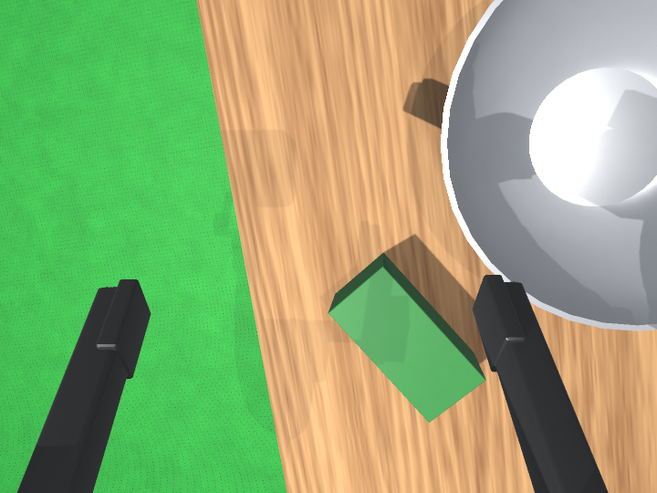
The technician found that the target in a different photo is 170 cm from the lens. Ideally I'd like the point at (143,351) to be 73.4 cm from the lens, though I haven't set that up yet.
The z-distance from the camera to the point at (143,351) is 131.4 cm.
